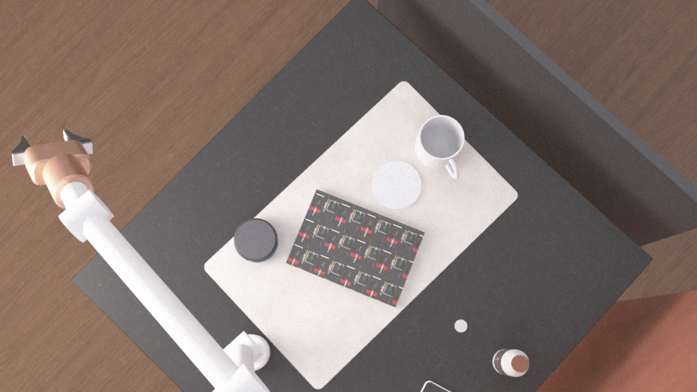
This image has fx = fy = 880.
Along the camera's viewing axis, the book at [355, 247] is 6 ft out.
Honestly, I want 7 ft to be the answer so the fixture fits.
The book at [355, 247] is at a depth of 6 ft.
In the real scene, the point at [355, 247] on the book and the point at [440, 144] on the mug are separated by 1 ft, point to point.
